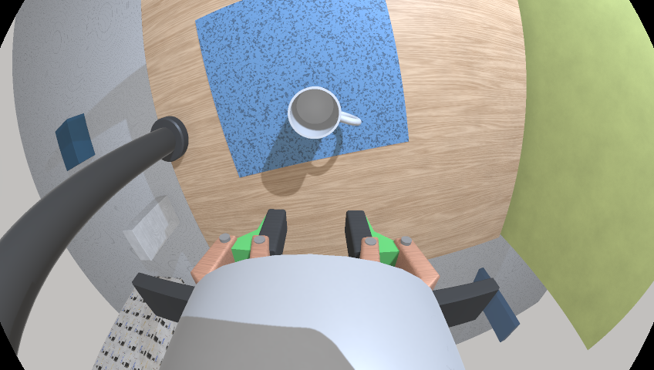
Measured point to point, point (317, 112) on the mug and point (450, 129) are 10.3 inches apart.
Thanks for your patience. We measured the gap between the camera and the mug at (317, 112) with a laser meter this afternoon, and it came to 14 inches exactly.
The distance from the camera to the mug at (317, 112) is 14 inches.
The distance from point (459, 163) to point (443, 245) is 9.2 inches.
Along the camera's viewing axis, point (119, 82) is 37.1 inches out.
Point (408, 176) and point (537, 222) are 16 inches apart.
